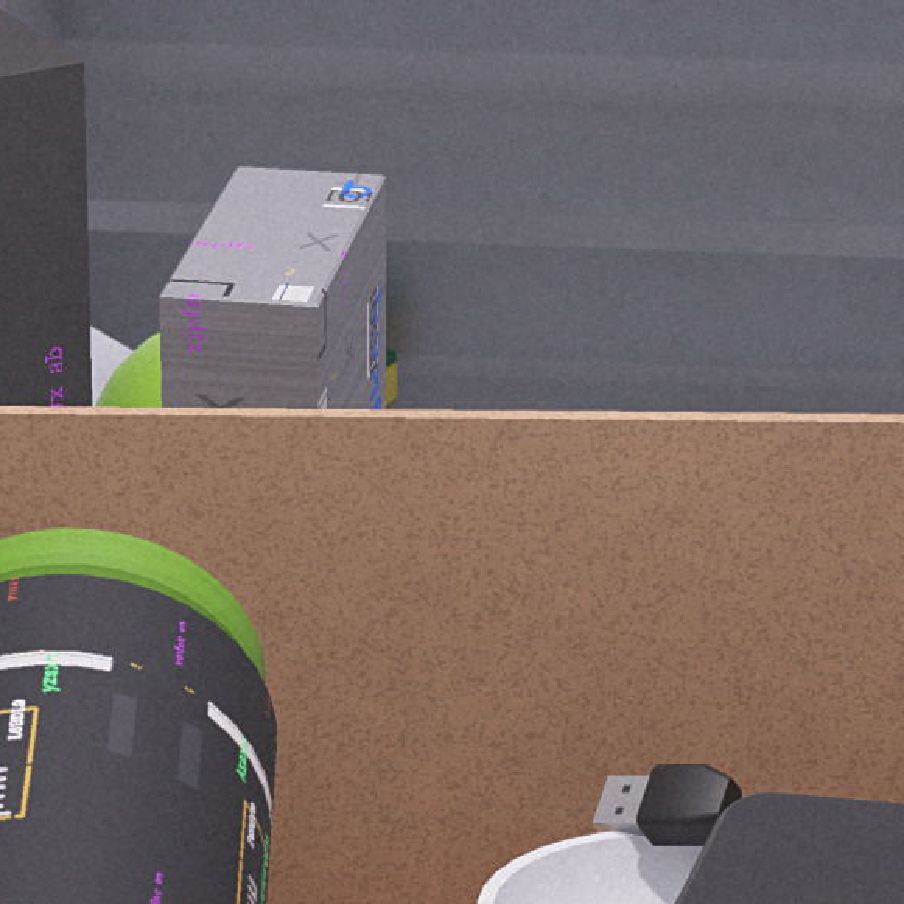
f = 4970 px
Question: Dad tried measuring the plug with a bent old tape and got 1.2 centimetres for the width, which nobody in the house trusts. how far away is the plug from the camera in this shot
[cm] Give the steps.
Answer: Actual size: about 1.7 cm
Opposite edges: (666, 764), (666, 845)
Size in the image = 845 - 764 = 81 px
Distance from the camera = focal length * actual size / size in the image = 4970 * 1.7 / 81 = 104.3 cm
